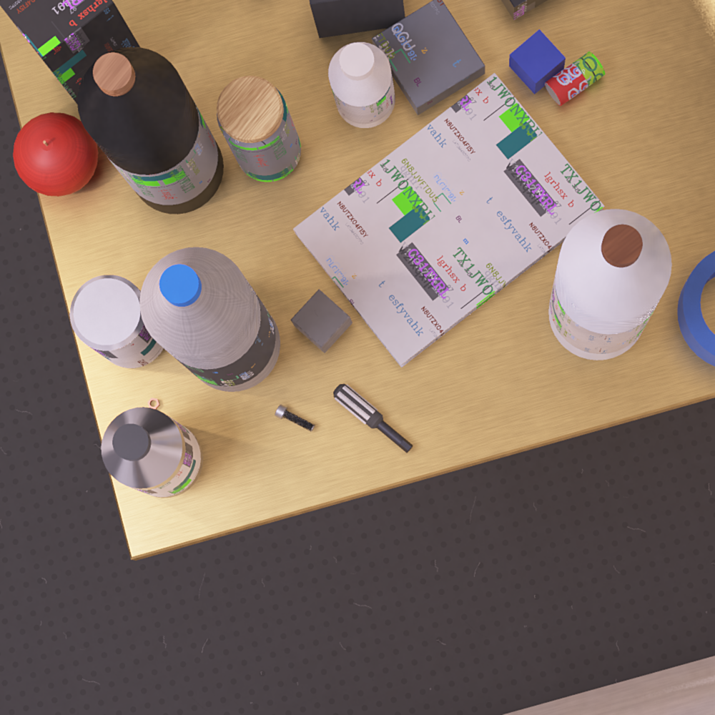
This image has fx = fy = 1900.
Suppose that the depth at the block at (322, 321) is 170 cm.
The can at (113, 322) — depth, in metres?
The depth is 1.63 m.
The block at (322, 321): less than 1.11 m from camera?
No.
